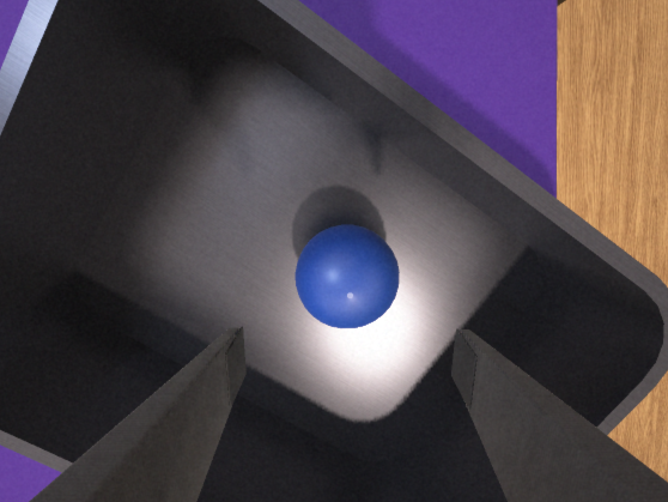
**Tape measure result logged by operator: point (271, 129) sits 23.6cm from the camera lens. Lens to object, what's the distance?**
23.6cm.

